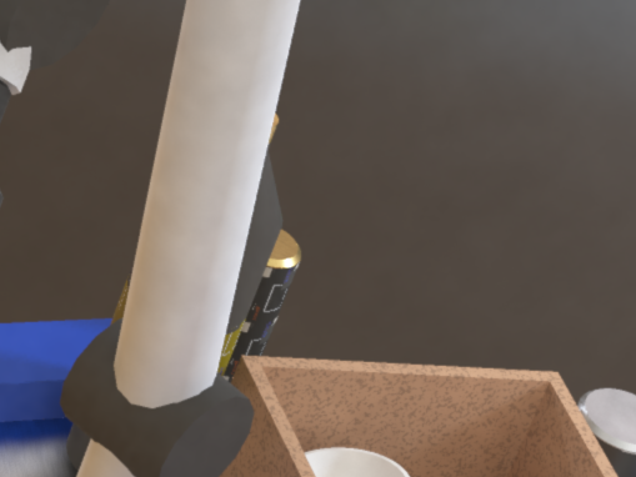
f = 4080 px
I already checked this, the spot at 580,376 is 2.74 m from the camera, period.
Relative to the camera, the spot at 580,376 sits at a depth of 2.74 m.
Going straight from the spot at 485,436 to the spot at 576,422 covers 0.06 m.
